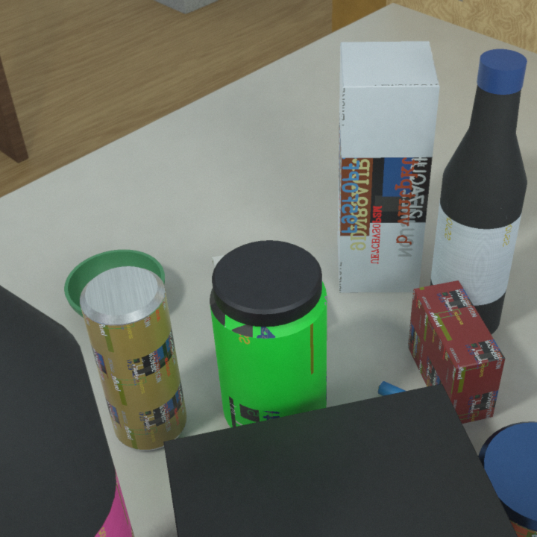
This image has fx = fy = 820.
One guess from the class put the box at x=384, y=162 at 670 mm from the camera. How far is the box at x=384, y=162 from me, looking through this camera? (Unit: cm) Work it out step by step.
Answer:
Physical size ≈ 6.9 cm
Edges: (339, 166), (431, 167)
Size in the image = √((431 - 339)² + (167 - 166)²) = 92 px
Depth = focal length × physical size / size in the image = 820 × 6.9 / 92 = 61.5 cm
